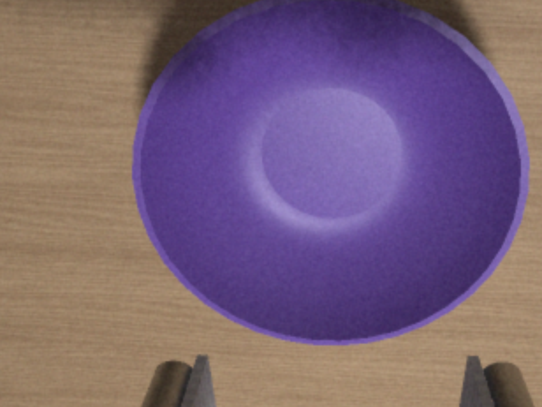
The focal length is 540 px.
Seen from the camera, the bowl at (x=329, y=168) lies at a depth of 0.24 m.
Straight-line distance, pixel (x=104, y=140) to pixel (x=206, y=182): 0.05 m.
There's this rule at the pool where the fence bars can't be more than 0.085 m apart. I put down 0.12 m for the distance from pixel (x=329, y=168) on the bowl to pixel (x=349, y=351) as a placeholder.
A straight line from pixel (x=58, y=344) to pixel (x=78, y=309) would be 0.03 m long.
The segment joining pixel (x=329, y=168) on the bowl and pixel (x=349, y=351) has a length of 0.11 m.
